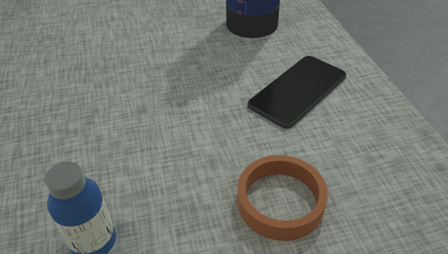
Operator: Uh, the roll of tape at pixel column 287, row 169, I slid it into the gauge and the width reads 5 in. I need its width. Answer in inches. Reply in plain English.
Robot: In reality, the roll of tape at pixel column 287, row 169 is 5 in wide.
